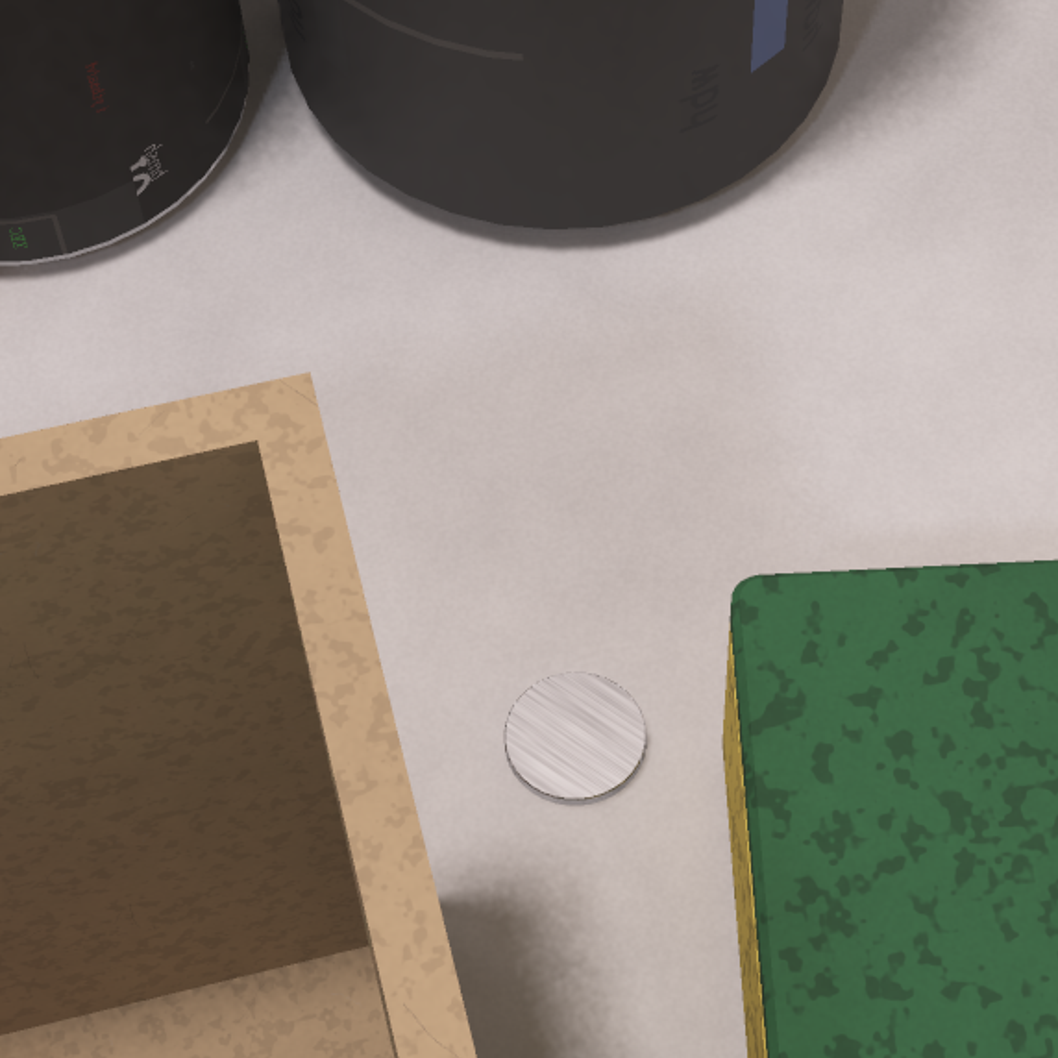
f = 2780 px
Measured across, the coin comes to 18 millimeters.
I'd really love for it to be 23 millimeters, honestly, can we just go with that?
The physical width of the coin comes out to 18 millimeters.
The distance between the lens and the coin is 358 millimeters.
